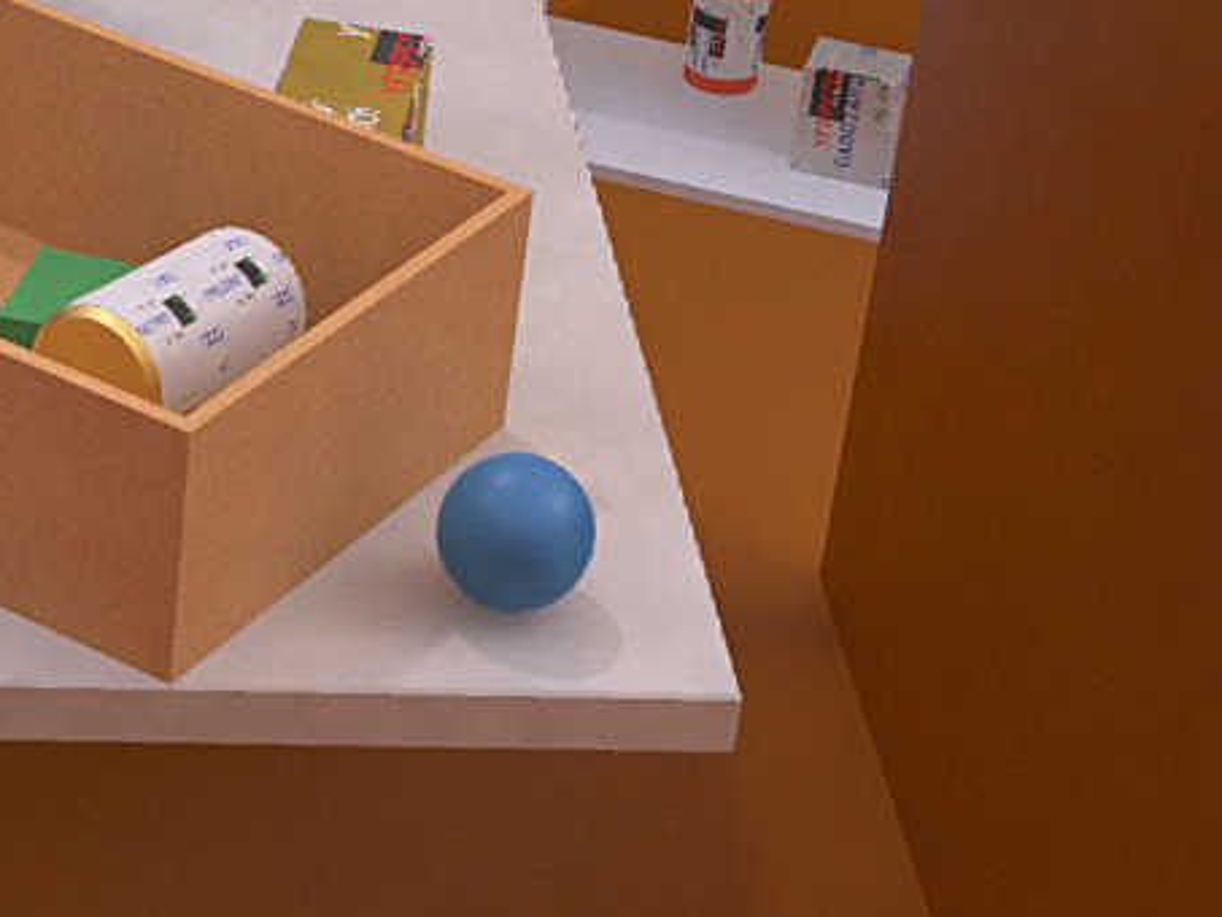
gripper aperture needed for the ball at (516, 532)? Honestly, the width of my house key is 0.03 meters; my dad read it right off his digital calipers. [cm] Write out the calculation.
Distance ≈ 168.7 cm
Opposite edges: (435, 532), (594, 532)
Span in pixels = 594 - 435 = 159 px
Focal length ≈ 4100 px
Actual span = distance · span in pixels / focal length = 168.7 · 159 / 4100 = 6.5 cm
